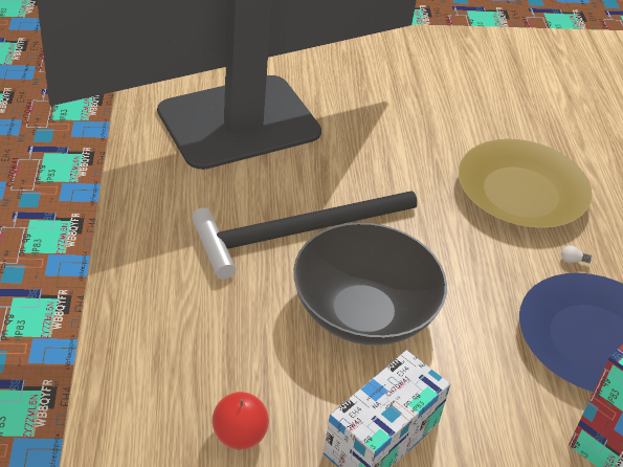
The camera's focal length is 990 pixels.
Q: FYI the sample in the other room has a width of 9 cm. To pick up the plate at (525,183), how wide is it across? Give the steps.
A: Distance from the camera ≈ 141.7 cm
Edge pixels: (461, 162), (588, 204)
Size in pixels = √((588 - 461)² + (204 - 162)²) = 134 px
Physical size = distance from the camera × size in pixels / focal length = 141.7 × 134 / 990 = 19.2 cm
